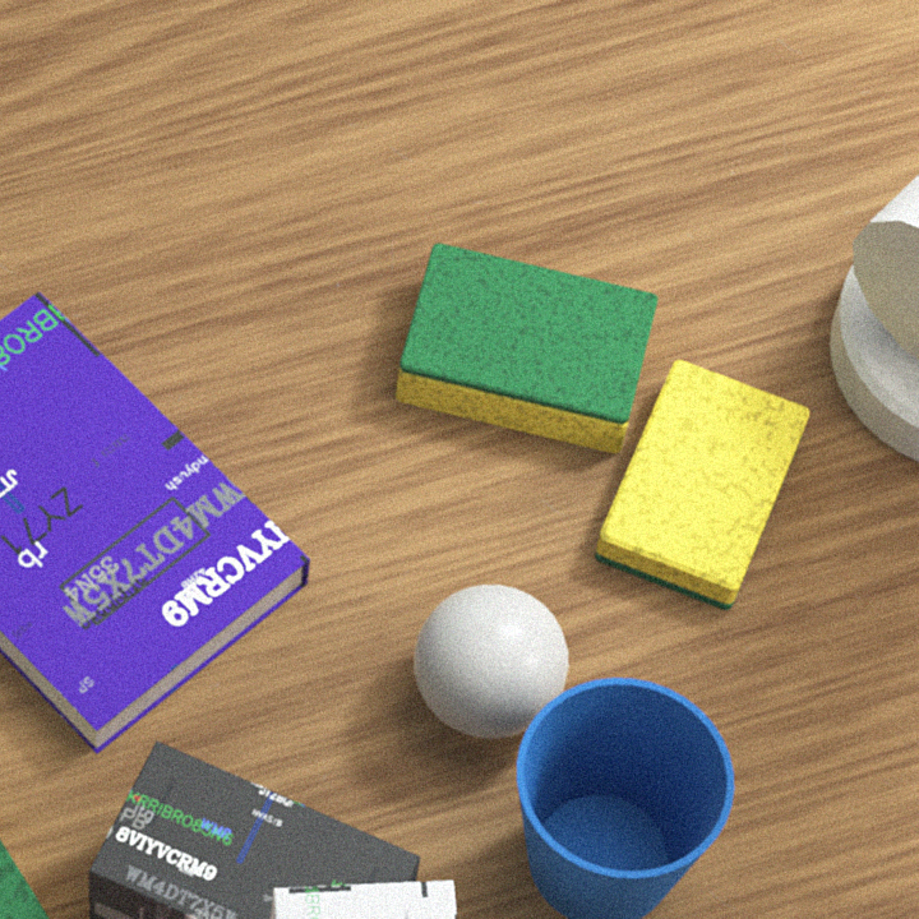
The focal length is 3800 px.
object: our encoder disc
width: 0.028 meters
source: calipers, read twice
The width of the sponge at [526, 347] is 0.1 meters.
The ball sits 1.62 meters from the camera.
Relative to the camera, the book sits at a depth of 1.69 meters.
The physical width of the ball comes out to 0.06 meters.
